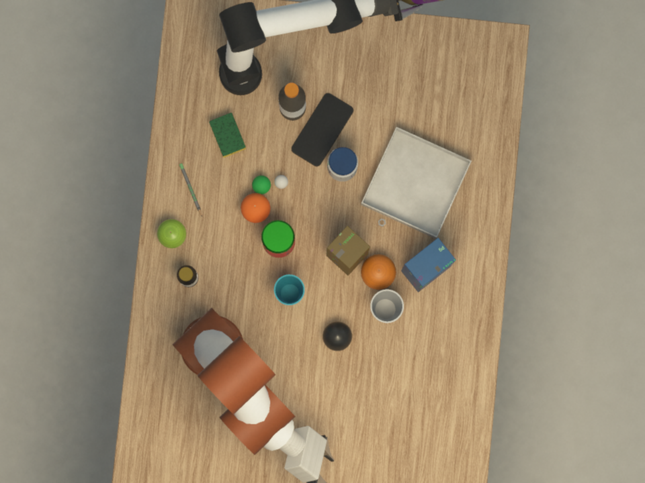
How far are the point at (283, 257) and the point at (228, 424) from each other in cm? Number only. 52
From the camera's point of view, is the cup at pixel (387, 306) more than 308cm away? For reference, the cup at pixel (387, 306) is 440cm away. Yes.
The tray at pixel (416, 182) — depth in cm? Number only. 443
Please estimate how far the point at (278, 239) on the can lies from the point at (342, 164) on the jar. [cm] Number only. 22
